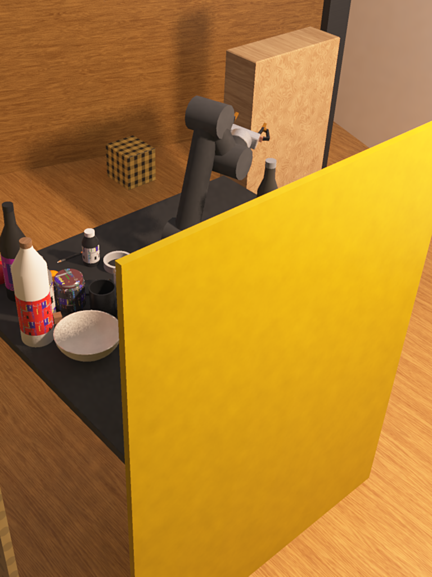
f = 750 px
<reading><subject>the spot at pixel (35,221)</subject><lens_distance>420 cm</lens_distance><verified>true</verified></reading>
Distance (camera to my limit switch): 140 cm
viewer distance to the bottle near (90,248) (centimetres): 227
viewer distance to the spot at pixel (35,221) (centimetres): 420
